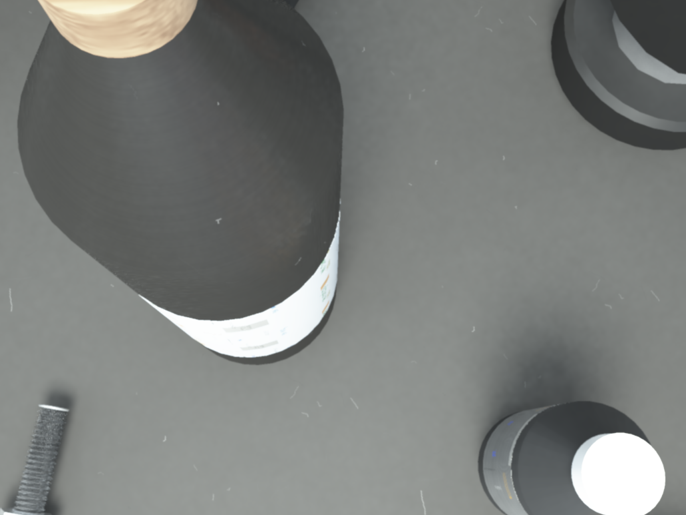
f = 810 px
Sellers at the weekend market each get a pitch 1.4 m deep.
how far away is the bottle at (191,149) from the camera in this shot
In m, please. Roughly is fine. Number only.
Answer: 0.18
